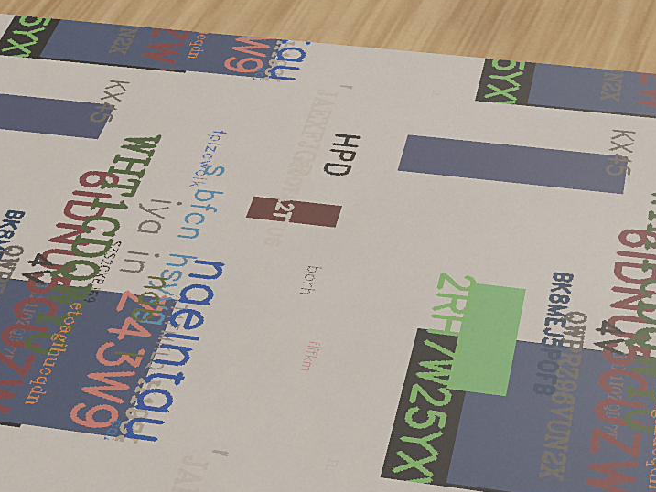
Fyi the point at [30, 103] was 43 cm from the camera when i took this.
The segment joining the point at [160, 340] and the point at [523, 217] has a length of 8.5 cm.
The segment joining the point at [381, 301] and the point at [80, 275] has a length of 6.5 cm.
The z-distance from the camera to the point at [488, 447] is 34.1 cm.
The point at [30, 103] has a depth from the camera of 43 cm.
